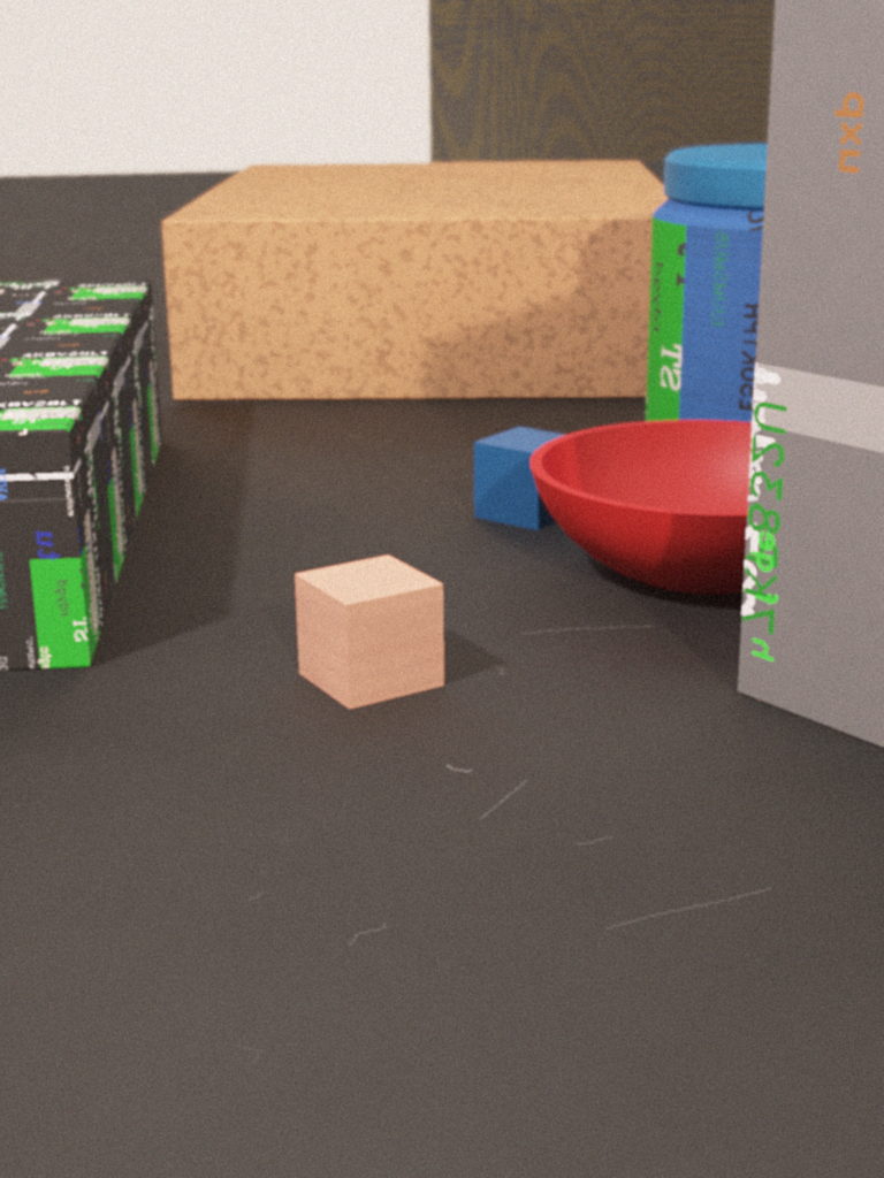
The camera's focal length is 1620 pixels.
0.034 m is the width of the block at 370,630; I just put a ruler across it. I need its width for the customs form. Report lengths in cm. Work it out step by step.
Real size = 3.4 cm (given)
There's nothing to calculate: the width is 3.4 cm.
